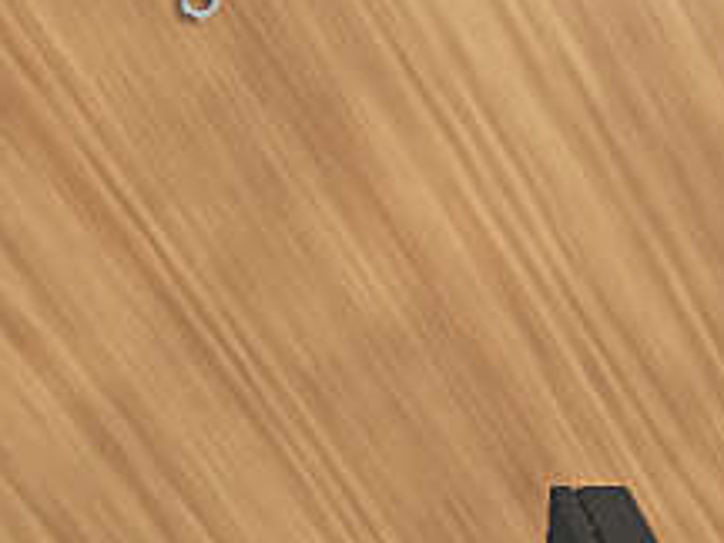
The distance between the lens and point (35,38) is 35.9 centimetres.
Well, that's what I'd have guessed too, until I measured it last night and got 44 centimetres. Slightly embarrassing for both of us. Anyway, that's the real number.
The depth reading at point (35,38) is 44 centimetres.
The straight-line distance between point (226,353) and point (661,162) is 16.8 centimetres.
